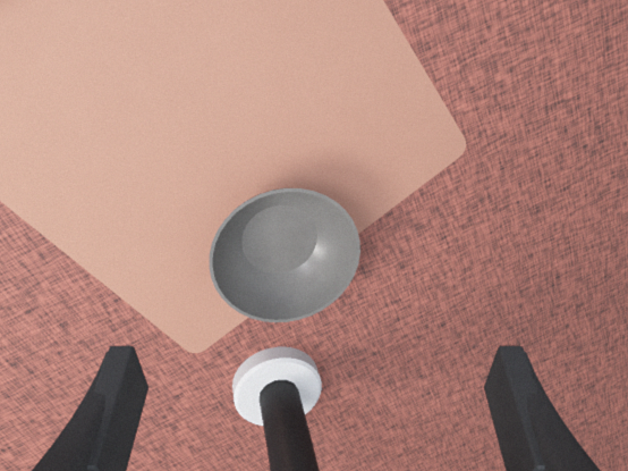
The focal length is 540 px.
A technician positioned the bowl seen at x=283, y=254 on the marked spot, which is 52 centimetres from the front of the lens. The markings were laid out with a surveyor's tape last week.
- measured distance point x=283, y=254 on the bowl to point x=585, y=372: 45.9 centimetres
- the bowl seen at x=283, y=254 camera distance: 52 centimetres
